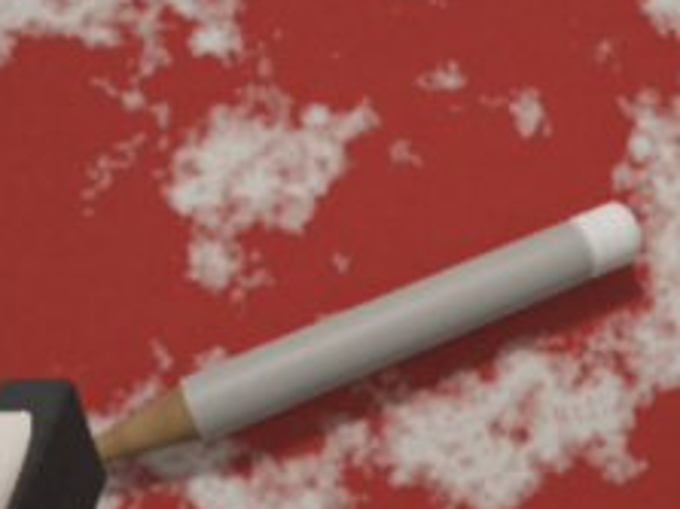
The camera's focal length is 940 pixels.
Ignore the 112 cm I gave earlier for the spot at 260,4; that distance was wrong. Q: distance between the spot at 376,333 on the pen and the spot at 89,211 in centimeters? 5 cm
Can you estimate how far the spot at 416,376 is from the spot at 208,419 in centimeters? 3 cm
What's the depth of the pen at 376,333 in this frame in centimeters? 14 cm
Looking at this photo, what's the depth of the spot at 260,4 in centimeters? 16 cm
